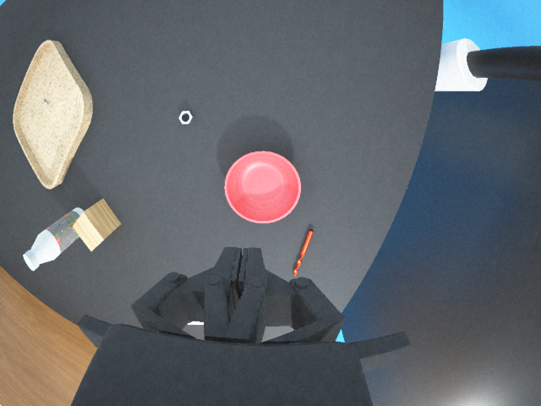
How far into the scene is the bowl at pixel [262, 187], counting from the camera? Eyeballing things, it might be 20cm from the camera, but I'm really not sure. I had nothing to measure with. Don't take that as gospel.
about 27.7cm
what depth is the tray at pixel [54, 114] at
about 21.8cm
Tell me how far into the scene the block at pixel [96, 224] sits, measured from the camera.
about 25.2cm
